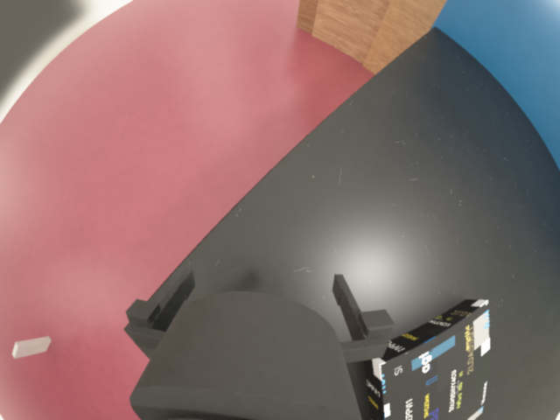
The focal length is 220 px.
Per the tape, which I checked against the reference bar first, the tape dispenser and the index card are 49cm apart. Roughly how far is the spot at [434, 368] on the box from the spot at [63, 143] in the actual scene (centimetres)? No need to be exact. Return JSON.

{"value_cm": 227}

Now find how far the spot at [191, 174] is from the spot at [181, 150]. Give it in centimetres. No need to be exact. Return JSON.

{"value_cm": 17}

